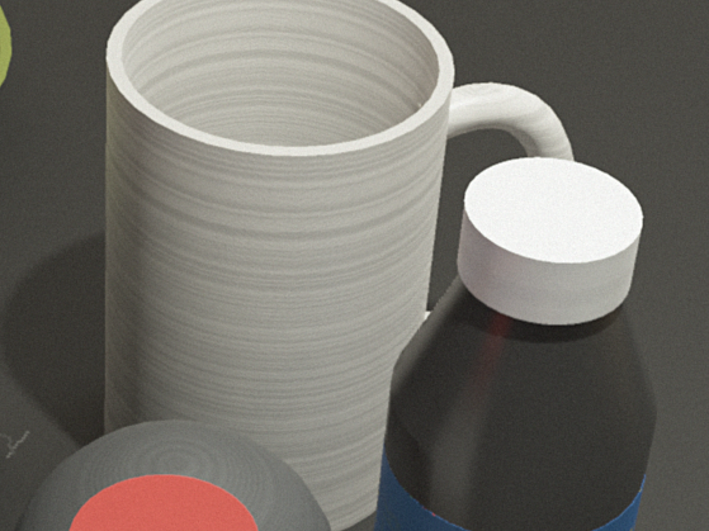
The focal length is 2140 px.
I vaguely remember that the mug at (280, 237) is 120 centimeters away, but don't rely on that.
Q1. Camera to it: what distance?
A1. approx. 43 centimeters

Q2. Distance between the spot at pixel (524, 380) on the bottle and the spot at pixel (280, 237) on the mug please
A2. approx. 8.5 centimeters

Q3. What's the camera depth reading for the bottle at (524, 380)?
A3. approx. 36.1 centimeters

